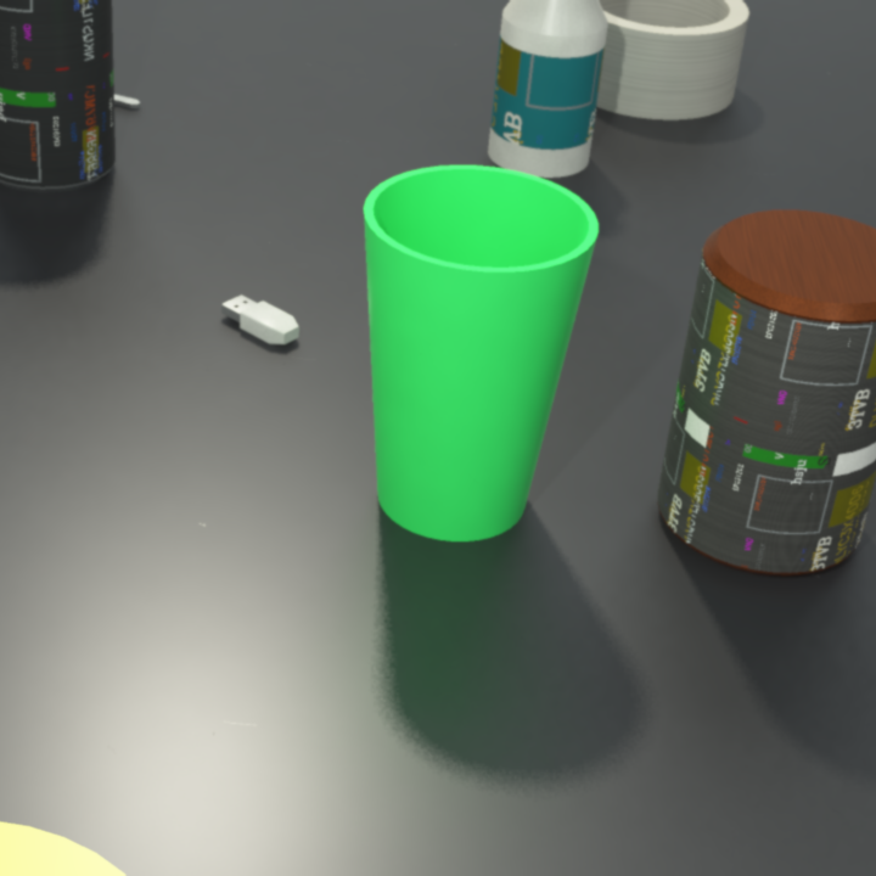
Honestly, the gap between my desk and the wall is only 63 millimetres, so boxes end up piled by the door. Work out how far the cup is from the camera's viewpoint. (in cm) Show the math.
Actual size ≈ 6.5 cm
Opposite edges: (371, 353), (565, 353)
Size in the image = 565 − 371 = 194 px
Focal length ≈ 1740 px
Distance = focal length × actual size ÷ size in the image = 1740 × 6.5 ÷ 194 = 58.3 cm
